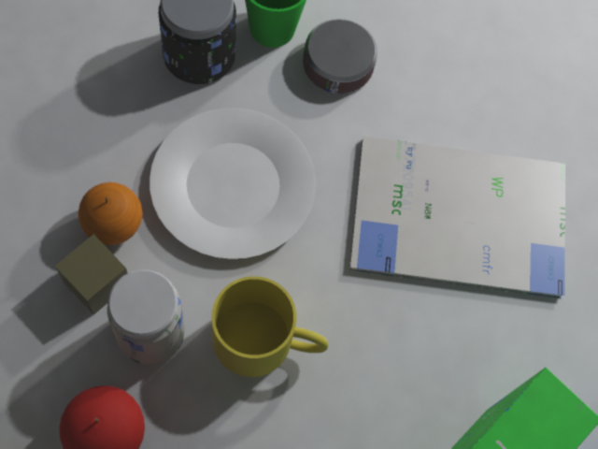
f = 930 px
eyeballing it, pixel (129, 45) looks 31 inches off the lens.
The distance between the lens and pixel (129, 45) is 43.1 inches.
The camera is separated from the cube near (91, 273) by 36.8 inches.
